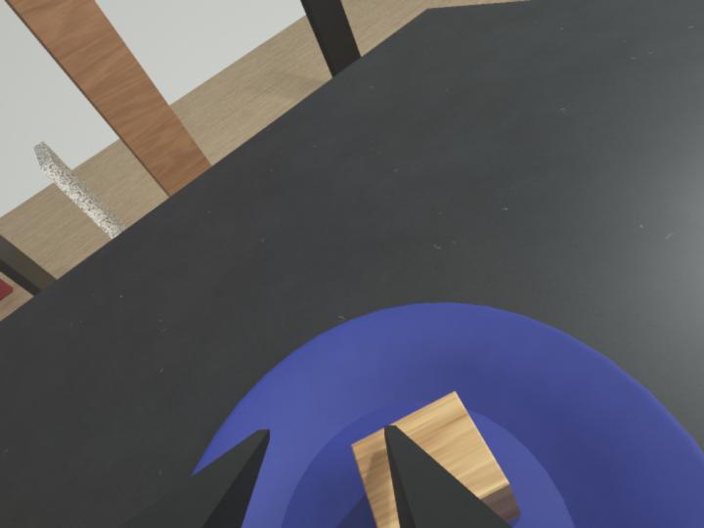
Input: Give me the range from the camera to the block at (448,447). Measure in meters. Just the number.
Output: 0.162
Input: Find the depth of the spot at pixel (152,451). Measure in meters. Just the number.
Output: 0.268
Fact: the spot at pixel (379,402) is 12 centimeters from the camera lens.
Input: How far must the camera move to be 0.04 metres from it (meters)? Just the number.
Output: 0.08
